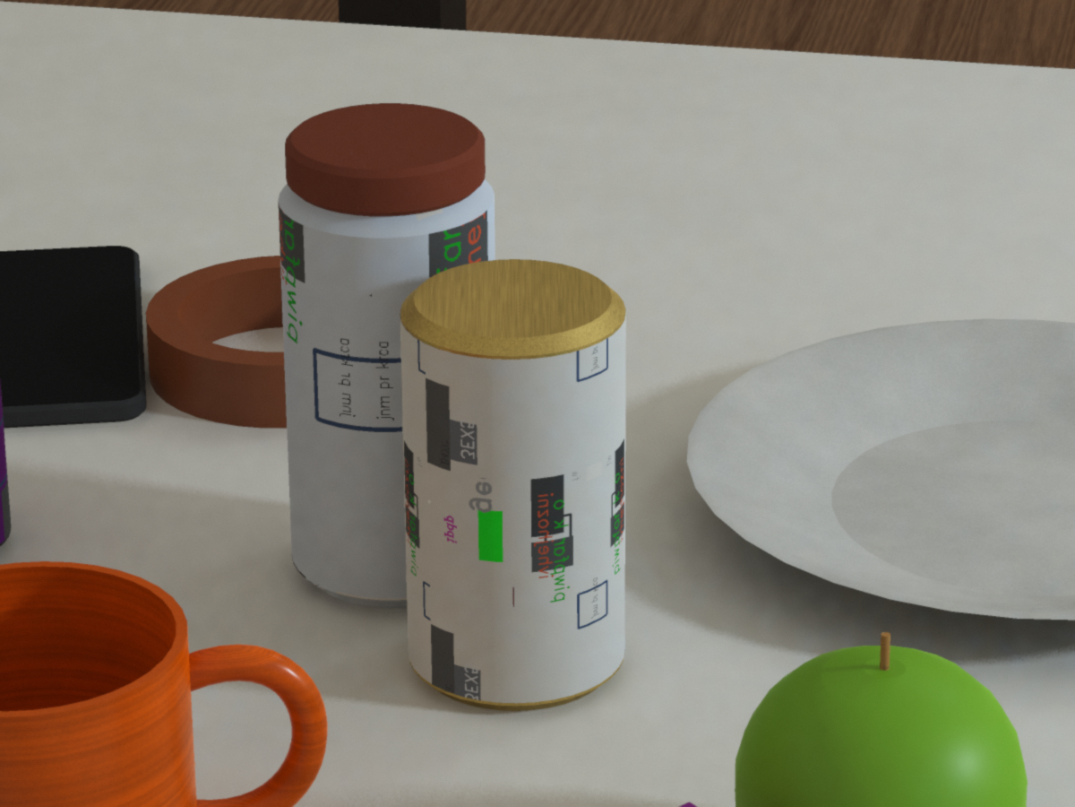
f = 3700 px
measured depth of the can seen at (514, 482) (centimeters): 107.1
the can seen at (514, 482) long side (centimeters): 13.4
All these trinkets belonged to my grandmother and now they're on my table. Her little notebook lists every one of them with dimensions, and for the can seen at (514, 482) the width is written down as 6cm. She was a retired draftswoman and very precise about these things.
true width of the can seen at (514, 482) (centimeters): 6
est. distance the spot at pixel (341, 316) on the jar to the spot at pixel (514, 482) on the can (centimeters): 8.1
